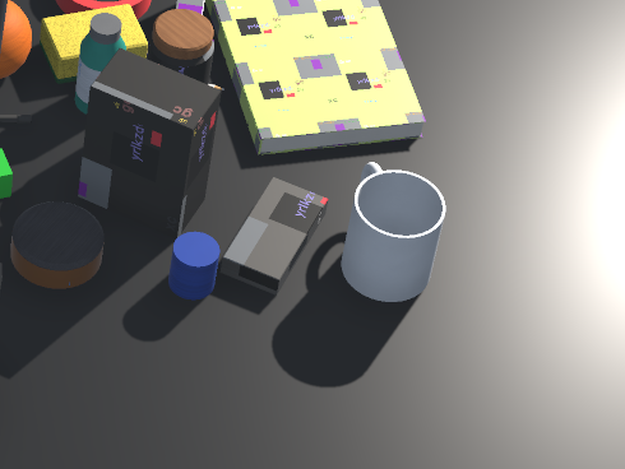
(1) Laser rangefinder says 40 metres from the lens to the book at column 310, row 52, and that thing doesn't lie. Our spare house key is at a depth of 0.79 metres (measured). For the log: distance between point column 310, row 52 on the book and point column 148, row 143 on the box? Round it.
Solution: 0.3 metres
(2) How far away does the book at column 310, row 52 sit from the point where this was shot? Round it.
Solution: It looks closer to 3.1 metres, so I'd double-check that 40 metres.
